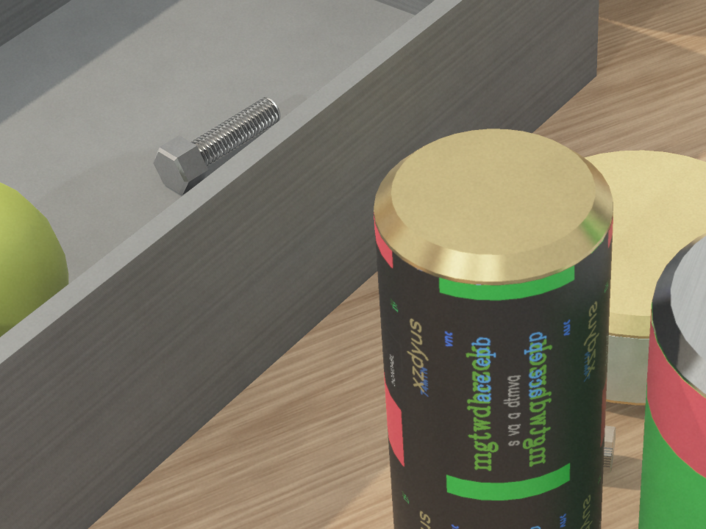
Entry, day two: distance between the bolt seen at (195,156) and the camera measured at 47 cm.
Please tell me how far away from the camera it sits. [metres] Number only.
0.47

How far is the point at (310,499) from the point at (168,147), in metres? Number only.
0.113

